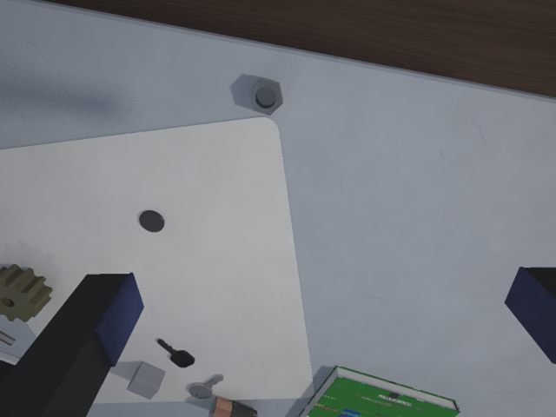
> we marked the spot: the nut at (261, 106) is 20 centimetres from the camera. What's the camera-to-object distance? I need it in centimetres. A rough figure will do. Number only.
20
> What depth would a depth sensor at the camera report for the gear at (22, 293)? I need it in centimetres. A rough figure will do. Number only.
27
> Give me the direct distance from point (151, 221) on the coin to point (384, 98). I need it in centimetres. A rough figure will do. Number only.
19
